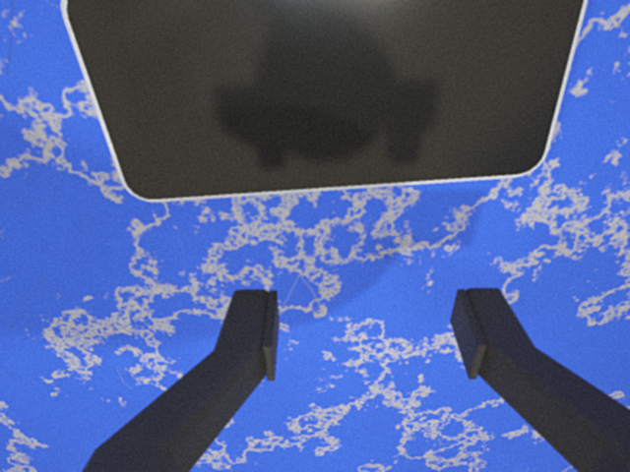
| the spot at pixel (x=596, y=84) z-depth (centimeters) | 15 |
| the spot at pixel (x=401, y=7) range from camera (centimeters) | 12 |
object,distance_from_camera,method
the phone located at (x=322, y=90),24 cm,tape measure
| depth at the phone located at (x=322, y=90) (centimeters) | 24 |
